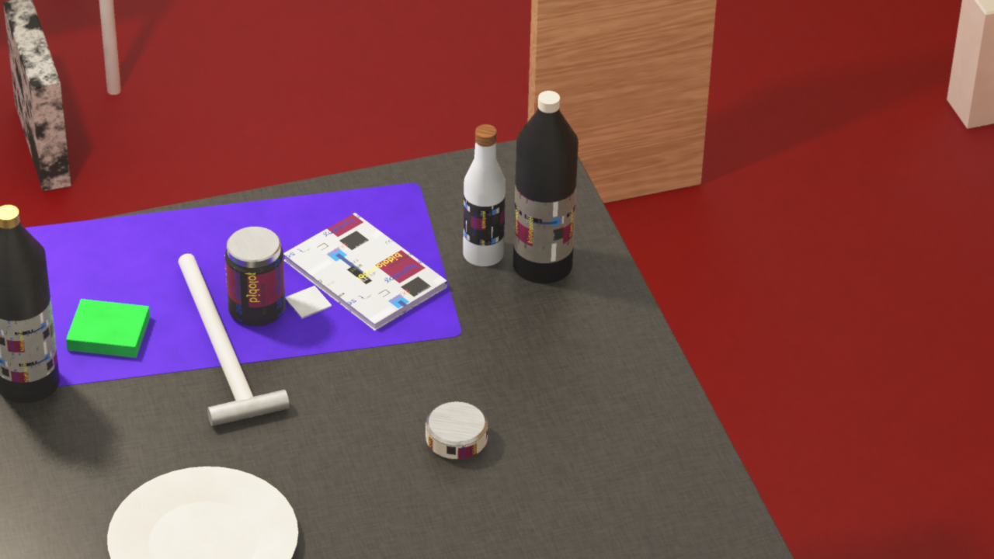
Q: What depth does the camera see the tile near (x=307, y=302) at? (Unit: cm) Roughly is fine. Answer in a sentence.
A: The camera is separated from the tile near (x=307, y=302) by 419 cm.
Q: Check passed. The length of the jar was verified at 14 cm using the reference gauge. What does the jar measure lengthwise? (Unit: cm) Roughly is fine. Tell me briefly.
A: Along its longest axis, the jar measures 14 cm.
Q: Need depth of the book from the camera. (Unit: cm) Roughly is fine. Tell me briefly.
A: The book sits 415 cm from the camera.
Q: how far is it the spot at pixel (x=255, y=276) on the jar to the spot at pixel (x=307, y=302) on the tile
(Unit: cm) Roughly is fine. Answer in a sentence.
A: The distance from the spot at pixel (x=255, y=276) on the jar to the spot at pixel (x=307, y=302) on the tile is 13 cm.
